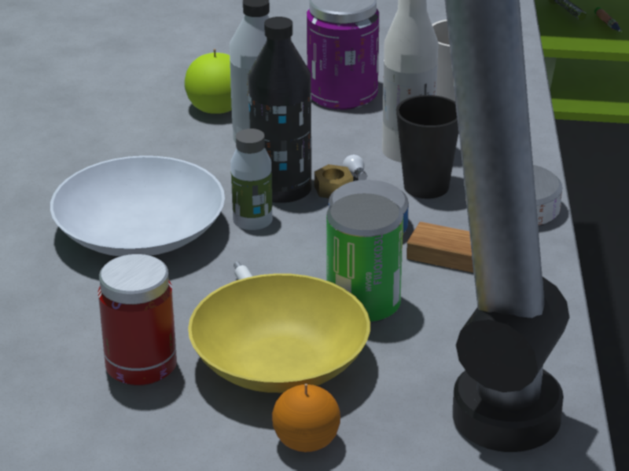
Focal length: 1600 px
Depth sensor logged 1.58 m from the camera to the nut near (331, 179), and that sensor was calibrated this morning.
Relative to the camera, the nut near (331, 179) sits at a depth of 1.58 m.
